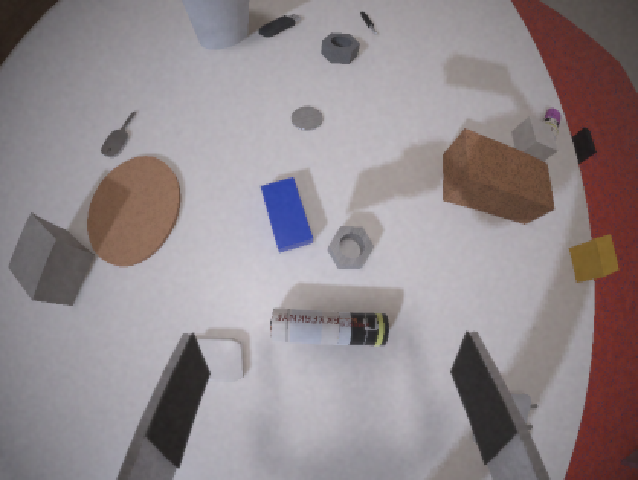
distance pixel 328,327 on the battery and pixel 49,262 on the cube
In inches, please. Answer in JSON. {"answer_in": 7.7}
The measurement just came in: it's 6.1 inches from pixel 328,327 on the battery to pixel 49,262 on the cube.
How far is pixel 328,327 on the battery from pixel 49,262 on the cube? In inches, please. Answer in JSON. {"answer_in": 6.1}
